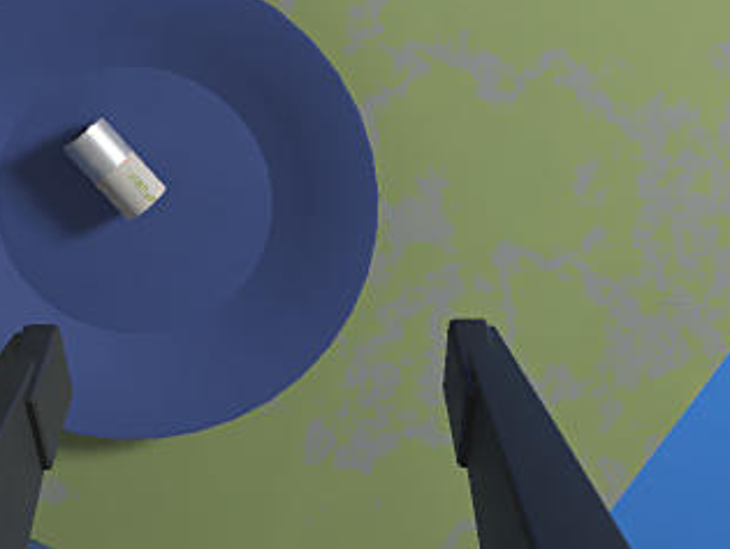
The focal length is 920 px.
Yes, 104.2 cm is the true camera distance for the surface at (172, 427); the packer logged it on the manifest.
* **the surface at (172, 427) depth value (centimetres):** 104.2
